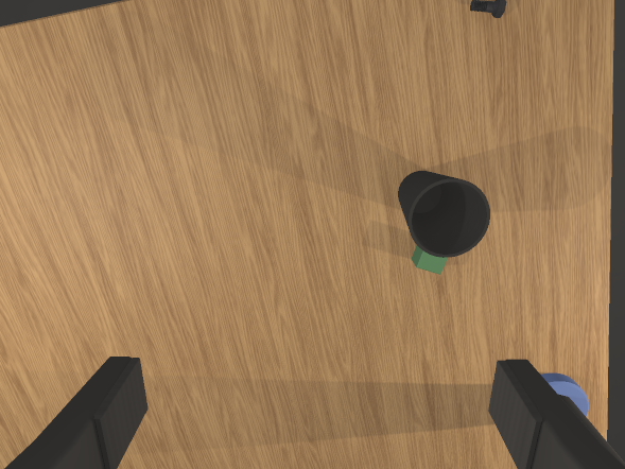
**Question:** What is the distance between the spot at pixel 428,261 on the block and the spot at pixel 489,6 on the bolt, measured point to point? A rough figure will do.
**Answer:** ~26 centimetres

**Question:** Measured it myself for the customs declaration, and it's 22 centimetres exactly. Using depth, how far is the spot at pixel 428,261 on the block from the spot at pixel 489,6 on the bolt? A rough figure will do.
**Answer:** 22 centimetres

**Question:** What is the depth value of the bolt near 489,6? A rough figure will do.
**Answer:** ~35 centimetres

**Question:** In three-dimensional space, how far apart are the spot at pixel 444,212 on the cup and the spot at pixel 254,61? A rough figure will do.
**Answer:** ~21 centimetres

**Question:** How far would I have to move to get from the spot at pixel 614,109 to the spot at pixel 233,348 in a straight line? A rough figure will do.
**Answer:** ~92 centimetres

